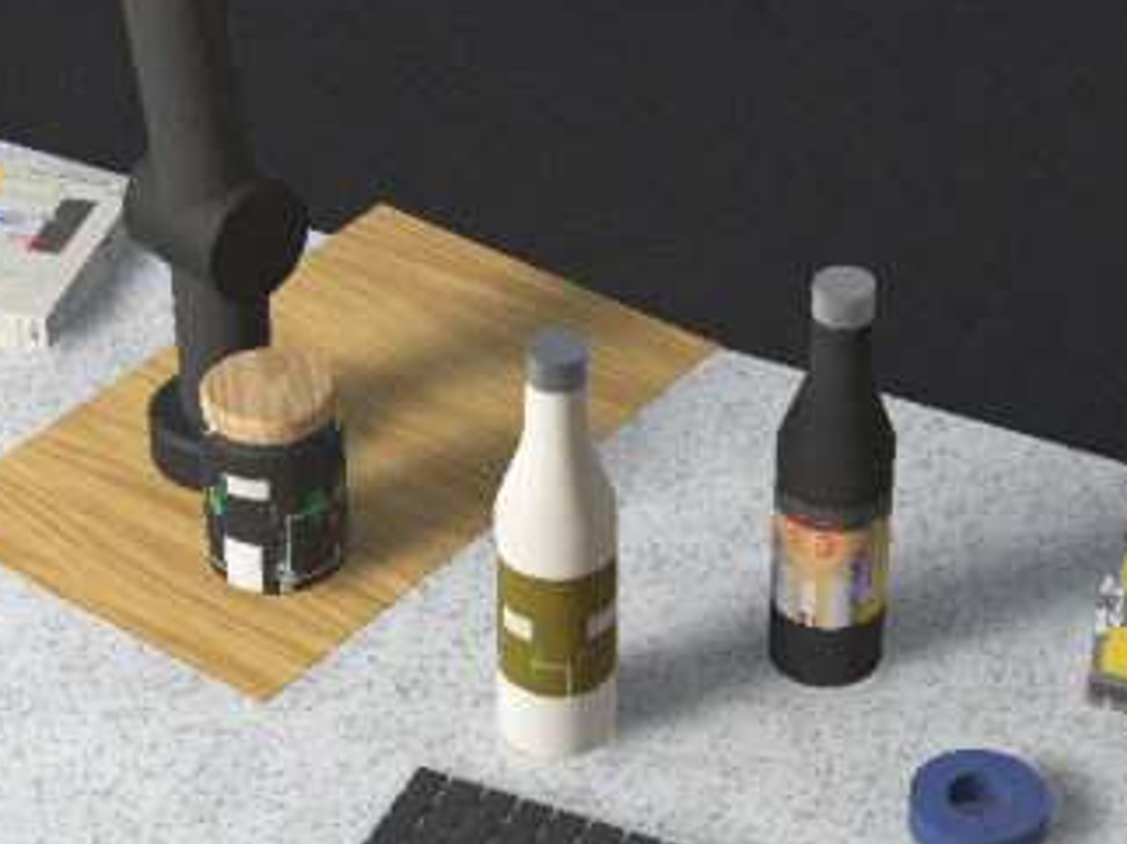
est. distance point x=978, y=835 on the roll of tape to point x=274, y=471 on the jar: 0.41 meters
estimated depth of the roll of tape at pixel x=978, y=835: 1.65 meters
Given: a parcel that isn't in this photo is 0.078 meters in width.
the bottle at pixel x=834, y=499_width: 0.06 meters
